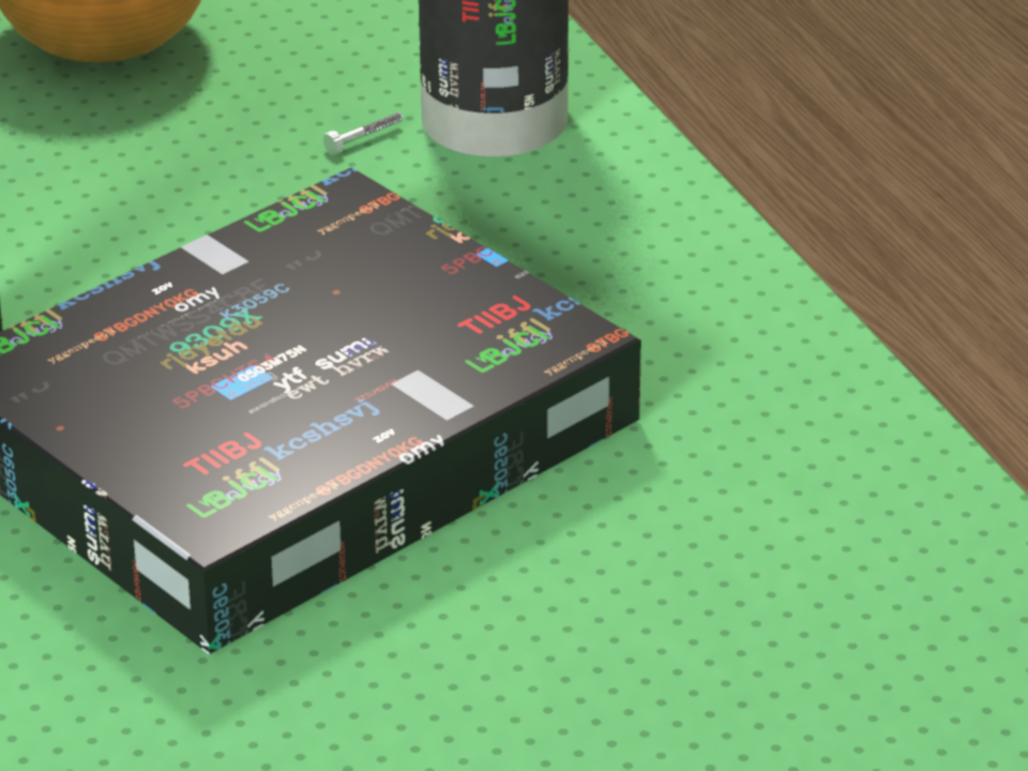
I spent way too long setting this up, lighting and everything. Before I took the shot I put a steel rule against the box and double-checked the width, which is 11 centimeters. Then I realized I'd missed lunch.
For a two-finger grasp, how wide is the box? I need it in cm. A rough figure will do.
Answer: 11 centimeters wide.
